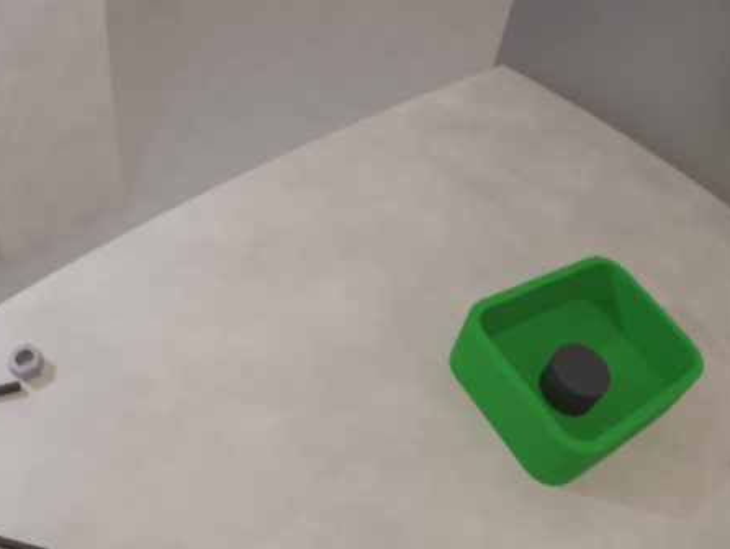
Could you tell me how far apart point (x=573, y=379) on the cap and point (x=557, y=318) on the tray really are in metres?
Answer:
Roughly 0.075 m.
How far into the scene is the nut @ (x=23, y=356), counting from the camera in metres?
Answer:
Roughly 0.316 m.
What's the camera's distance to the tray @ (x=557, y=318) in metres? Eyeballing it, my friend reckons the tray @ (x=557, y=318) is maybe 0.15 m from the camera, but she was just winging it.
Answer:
Roughly 0.414 m.
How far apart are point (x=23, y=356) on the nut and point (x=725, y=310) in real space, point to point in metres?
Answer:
Roughly 0.544 m.
